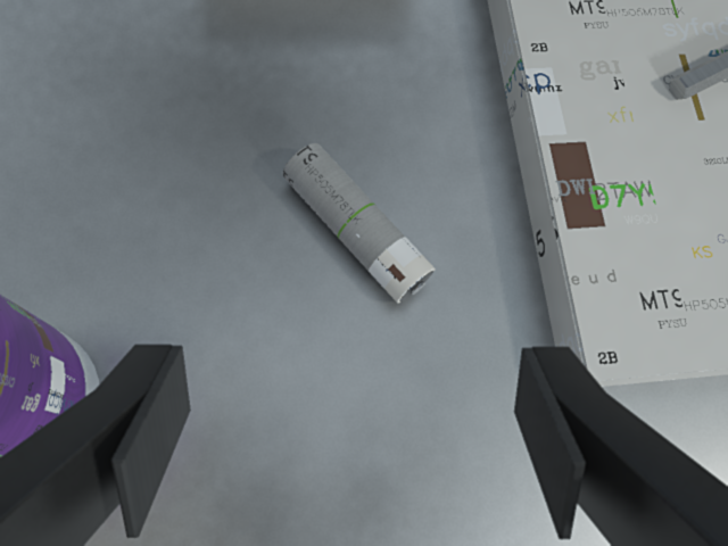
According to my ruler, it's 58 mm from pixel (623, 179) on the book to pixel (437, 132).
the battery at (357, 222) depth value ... 177 mm
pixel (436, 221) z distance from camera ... 194 mm
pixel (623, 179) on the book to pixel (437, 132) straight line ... 58 mm
